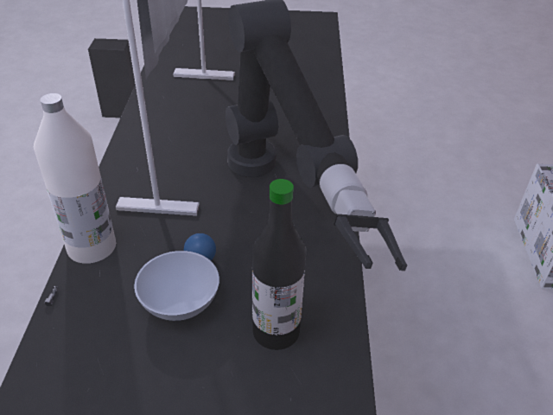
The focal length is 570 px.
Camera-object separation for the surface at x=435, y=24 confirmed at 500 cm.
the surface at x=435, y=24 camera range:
500 cm.
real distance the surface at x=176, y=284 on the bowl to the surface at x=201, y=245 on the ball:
10.7 cm.
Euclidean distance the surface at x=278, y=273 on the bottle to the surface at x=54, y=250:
215.3 cm.
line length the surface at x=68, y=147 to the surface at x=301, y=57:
124 cm.
